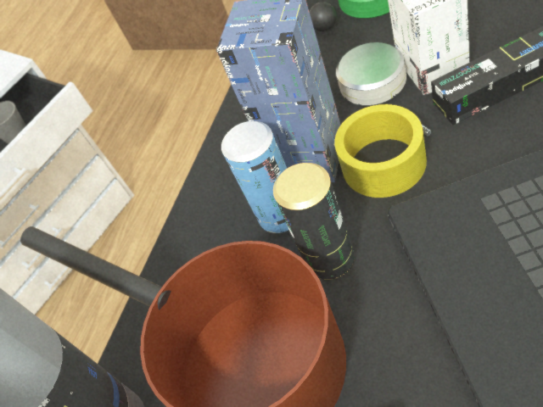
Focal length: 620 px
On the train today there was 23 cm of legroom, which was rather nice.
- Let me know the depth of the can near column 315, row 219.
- 55.2 cm or so.
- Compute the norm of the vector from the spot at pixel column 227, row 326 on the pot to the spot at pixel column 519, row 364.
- About 28 cm, straight-line.
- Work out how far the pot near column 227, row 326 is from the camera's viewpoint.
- Roughly 63.6 cm from the viewpoint.
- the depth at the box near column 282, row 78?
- That's 59.3 cm.
